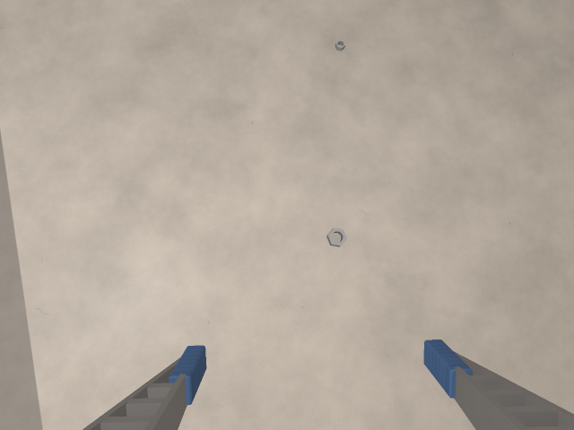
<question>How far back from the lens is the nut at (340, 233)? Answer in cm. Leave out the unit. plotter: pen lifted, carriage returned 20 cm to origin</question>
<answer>29.1</answer>
